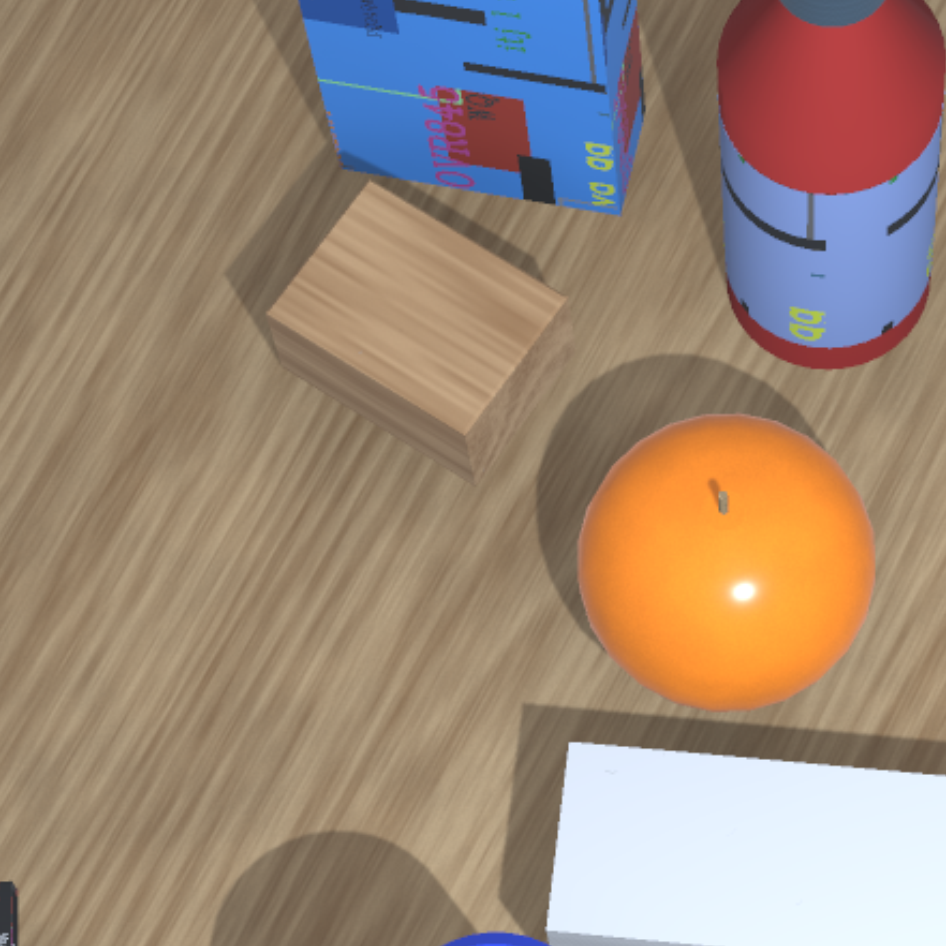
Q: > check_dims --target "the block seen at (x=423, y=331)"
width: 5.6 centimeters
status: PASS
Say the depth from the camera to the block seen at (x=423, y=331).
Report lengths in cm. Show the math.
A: Actual span = 5.6 cm (given)
Edges: (307, 259), (537, 401)
Apparent span = sqrt((537 - 307)^2 + (401 - 259)^2) = 270 px
Focal length ≈ 3710 px
Depth = focal length * actual span / apparent span = 3710 * 5.6 / 270 = 76.9 cm
